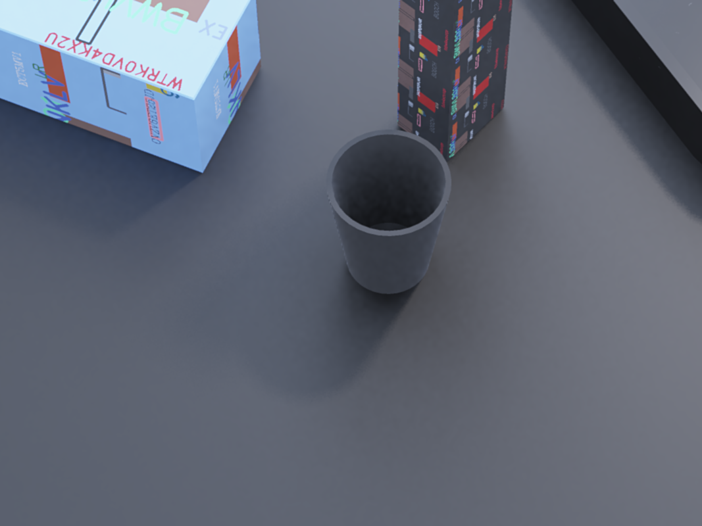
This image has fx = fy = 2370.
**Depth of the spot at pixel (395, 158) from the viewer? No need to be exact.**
1.3 m.

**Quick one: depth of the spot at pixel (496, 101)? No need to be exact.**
1.3 m.

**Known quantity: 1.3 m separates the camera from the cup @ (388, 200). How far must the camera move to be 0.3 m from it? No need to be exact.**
1 m.

